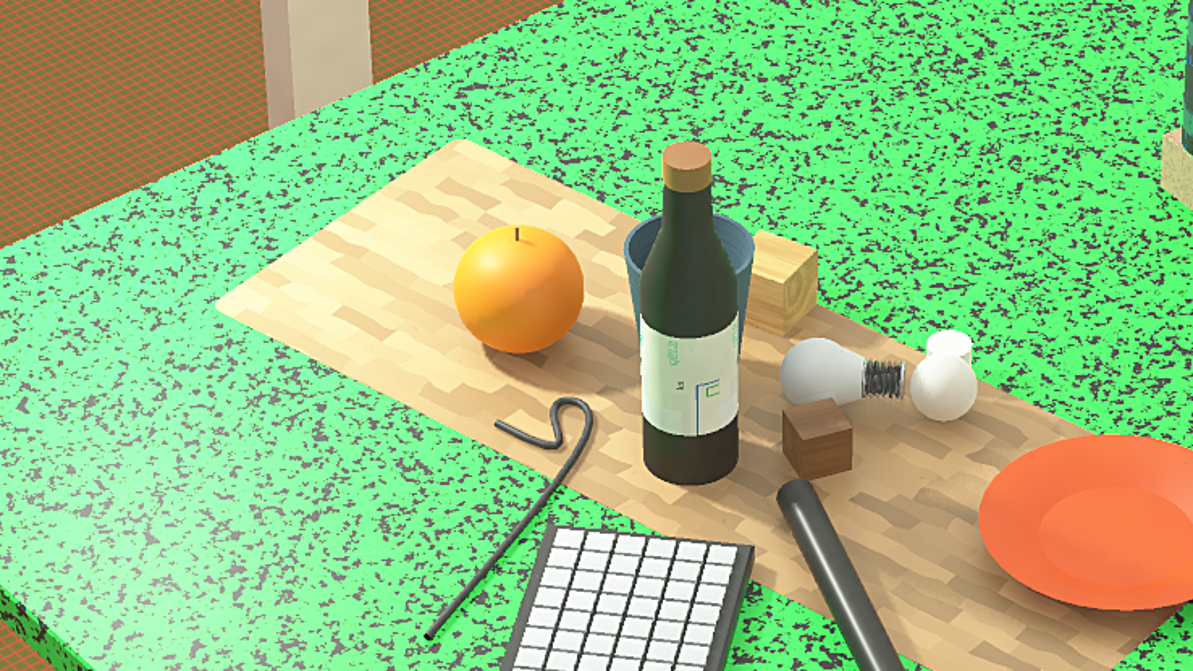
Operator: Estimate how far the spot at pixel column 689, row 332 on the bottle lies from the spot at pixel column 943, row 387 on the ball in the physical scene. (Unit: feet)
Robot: 0.6
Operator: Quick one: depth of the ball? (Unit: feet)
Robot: 11
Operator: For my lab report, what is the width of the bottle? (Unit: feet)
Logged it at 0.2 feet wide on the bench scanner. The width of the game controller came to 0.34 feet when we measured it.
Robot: 0.2
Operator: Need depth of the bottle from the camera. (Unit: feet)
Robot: 11.2
